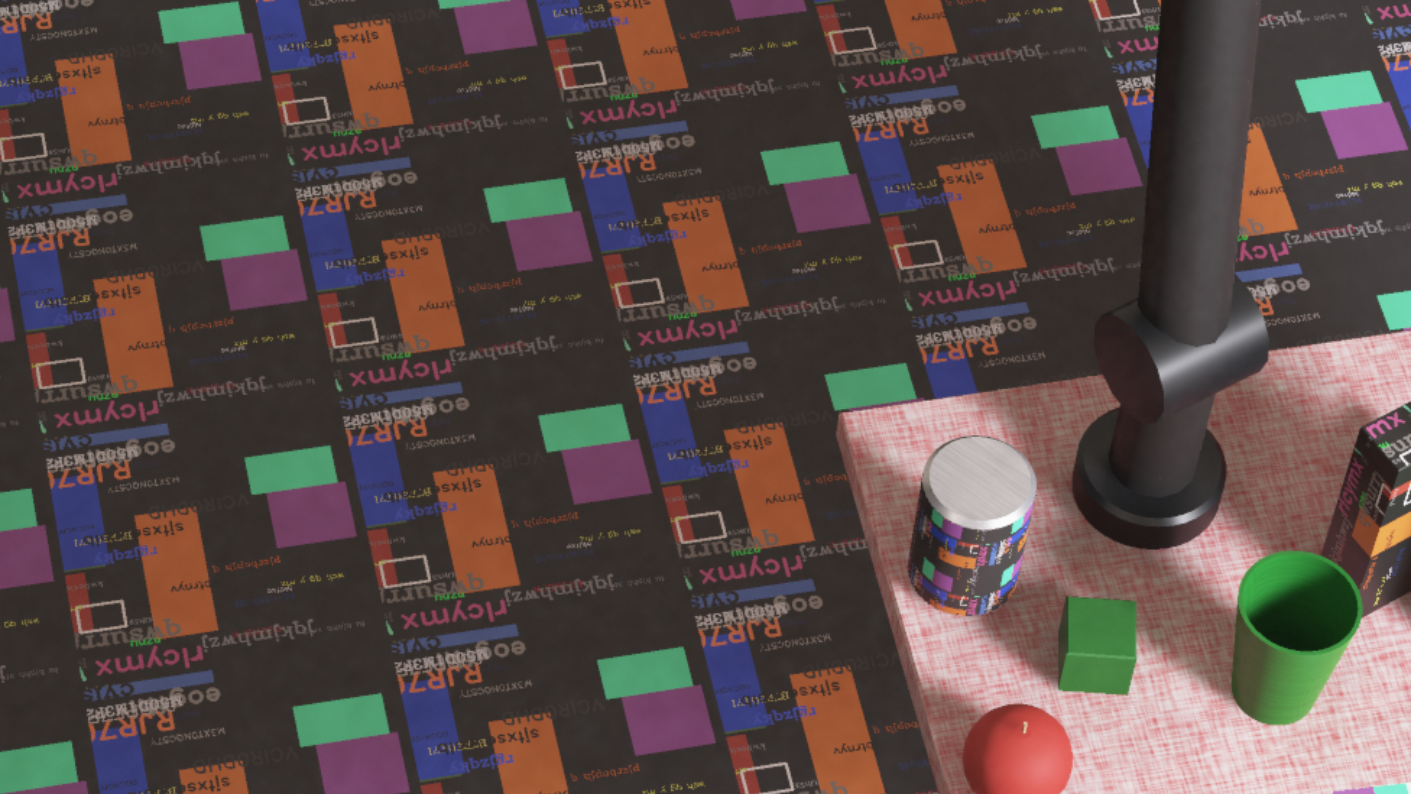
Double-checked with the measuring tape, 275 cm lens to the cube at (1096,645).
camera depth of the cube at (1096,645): 275 cm
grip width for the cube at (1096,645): 5 cm
